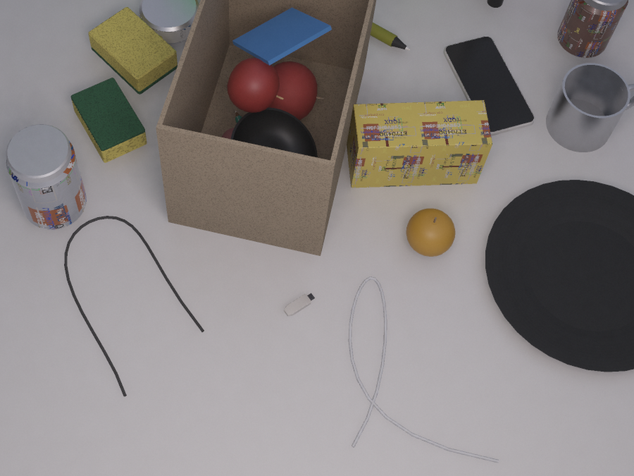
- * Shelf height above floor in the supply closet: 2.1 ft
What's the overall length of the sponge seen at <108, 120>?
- 0.3 ft
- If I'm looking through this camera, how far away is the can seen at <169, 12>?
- 4.7 ft
